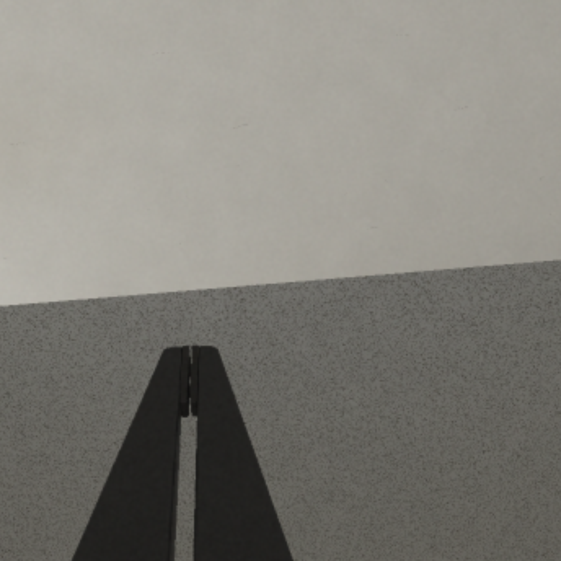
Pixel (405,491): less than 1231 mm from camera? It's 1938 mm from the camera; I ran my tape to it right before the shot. no
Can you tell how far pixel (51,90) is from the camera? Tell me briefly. The camera sees pixel (51,90) at a depth of 259 mm.
